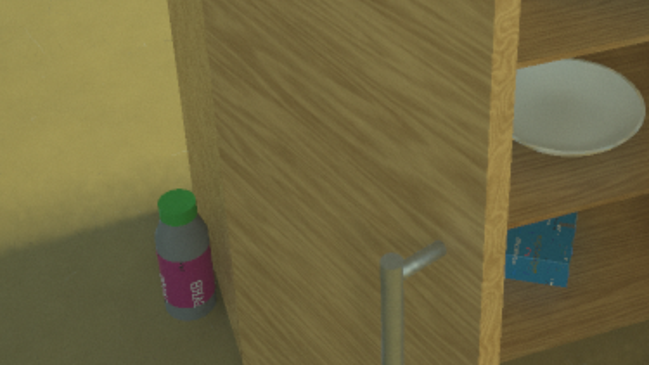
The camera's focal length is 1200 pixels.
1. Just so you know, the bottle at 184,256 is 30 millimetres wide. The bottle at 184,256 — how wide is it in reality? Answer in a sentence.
That's given as 30 millimetres.
